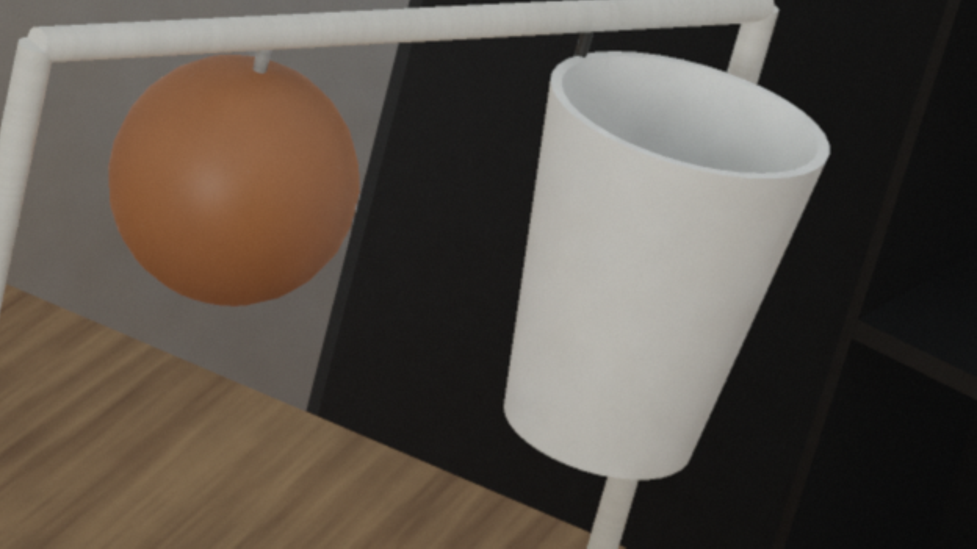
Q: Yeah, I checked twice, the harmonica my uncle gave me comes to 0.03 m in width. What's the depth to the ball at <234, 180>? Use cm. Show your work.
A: Actual size ≈ 6.4 cm
Endpoints: (110, 180), (357, 180)
Size in pixels = 357 − 110 = 247 px
Focal length ≈ 3240 px
Distance = focal length × actual size / size in pixels = 3240 × 6.4 / 247 = 84.0 cm
